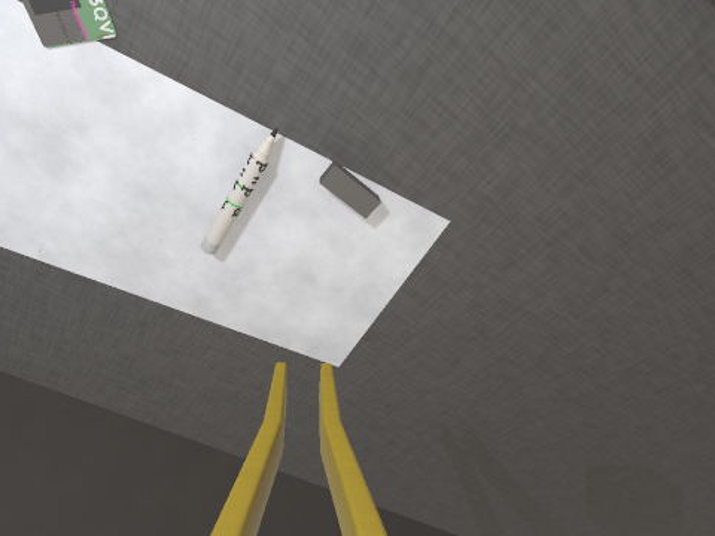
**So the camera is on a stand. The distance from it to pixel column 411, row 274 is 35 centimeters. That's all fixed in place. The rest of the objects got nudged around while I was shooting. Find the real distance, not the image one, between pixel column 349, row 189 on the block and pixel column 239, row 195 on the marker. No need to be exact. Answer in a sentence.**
In the real scene, pixel column 349, row 189 on the block and pixel column 239, row 195 on the marker are separated by 9 centimeters, point to point.

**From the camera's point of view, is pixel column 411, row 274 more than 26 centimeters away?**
yes

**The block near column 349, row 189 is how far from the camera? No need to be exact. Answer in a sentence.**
Seen from the camera, the block near column 349, row 189 lies at a depth of 28 centimeters.

